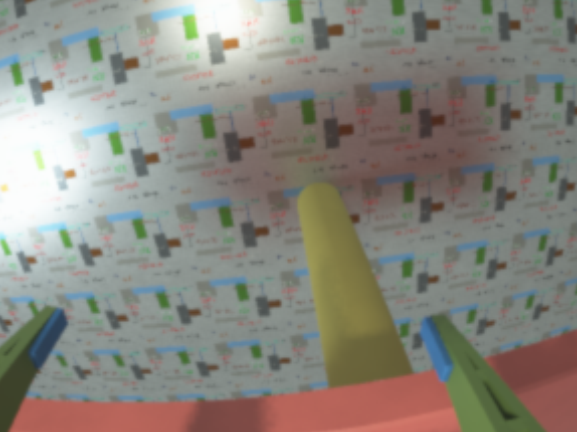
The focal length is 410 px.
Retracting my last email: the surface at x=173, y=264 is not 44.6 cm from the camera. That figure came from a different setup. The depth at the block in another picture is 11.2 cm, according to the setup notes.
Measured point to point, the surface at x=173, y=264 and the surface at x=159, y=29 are 49.1 cm apart.
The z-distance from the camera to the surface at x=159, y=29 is 65.4 cm.
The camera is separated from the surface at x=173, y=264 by 86.1 cm.
